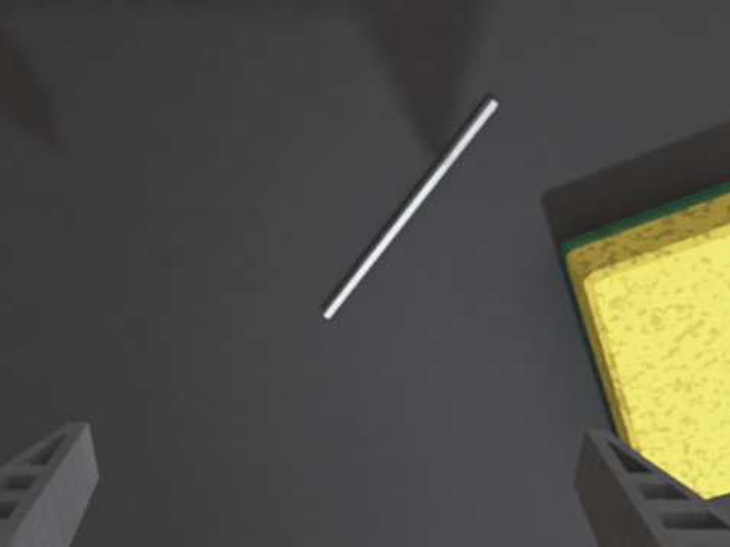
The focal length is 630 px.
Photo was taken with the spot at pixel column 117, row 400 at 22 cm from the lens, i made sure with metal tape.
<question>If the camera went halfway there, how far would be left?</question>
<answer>11 cm.</answer>
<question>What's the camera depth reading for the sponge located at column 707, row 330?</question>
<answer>~18.2 cm.</answer>
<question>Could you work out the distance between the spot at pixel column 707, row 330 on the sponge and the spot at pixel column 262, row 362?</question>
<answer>~13.7 cm.</answer>
